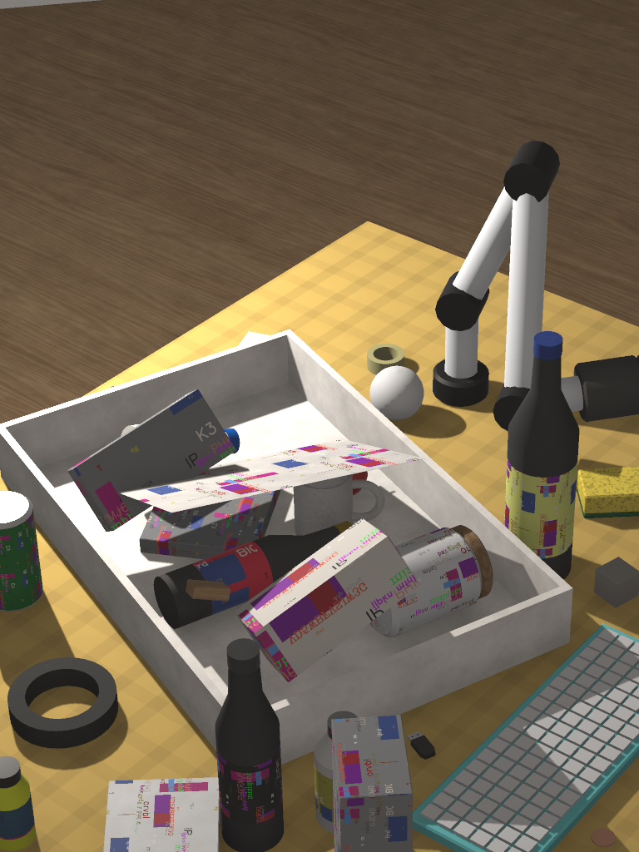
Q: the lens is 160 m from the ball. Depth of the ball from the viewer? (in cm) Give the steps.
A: 160 m can't be right, so I'll go by the picture.
True span ≈ 6.6 cm
Edges: (378, 373), (416, 411)
Apparent span = √((416 − 378)² + (411 − 373)²) = 54 px
Focal length ≈ 2090 px
Depth = focal length × true span / apparent span = 2090 × 6.6 / 54 = 255.4 cm
